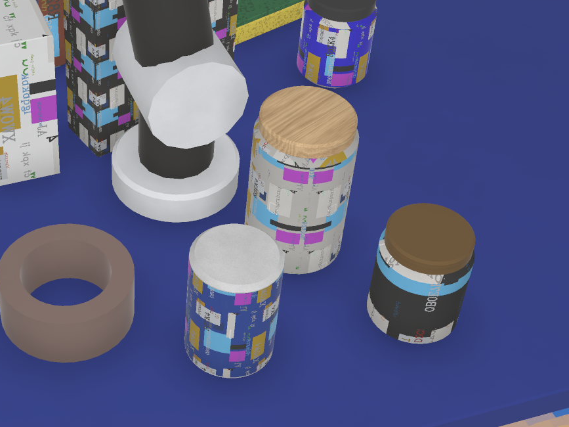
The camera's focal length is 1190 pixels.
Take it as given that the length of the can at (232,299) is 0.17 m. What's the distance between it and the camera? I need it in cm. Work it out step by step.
Actual span = 17.0 cm, as given
Opposite edges: (222, 376), (241, 224)
Apparent span = sqrt((241 - 222)^2 + (376 - 224)^2) = 153 px
Depth = focal length * actual span / apparent span = 1190 * 17.0 / 153 = 132.2 cm
